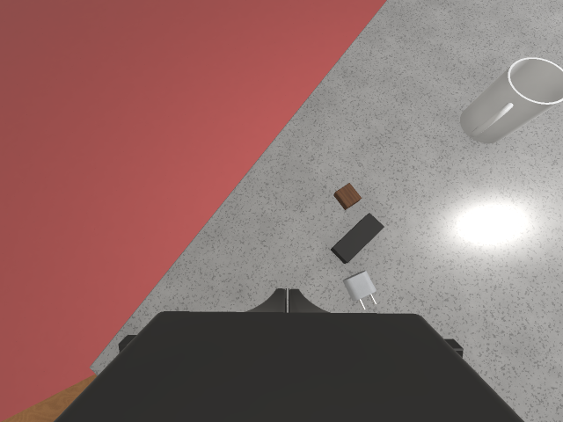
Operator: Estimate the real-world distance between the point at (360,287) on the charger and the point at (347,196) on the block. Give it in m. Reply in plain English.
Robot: They're about 0.148 metres apart.
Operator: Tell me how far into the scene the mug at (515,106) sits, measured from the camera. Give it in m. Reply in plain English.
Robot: I'd estimate 0.347 metres.
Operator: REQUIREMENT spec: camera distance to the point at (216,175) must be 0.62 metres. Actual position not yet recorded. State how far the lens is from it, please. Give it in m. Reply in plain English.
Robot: Its depth is about 1.371 metres.
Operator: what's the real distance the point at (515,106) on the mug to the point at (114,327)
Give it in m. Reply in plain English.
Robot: I'd say 1.648 metres.
